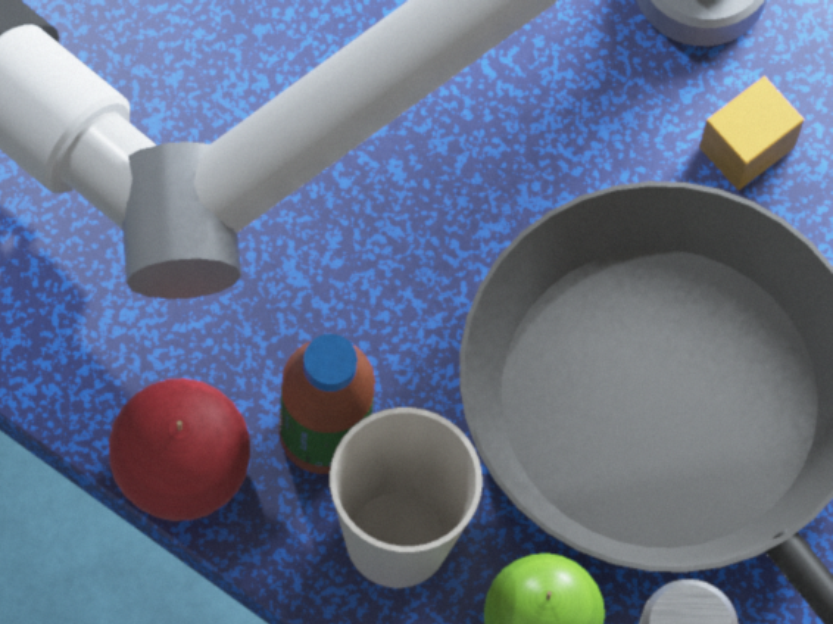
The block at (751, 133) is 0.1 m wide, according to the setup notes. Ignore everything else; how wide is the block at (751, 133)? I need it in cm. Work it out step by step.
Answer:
Actual size ≈ 10.0 cm (from the question)
Answer: 10.0 cm
